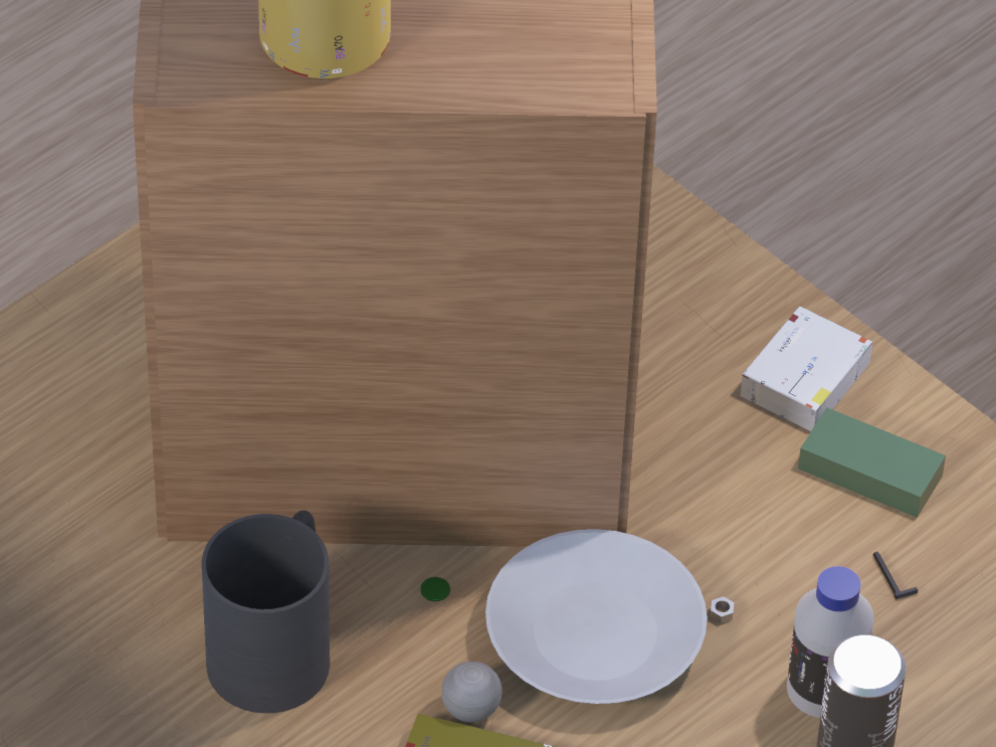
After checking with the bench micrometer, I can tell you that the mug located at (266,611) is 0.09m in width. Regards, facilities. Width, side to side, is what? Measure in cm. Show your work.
Real span = 9.0 cm, as given
There's nothing to calculate: the width is 9.0 cm.
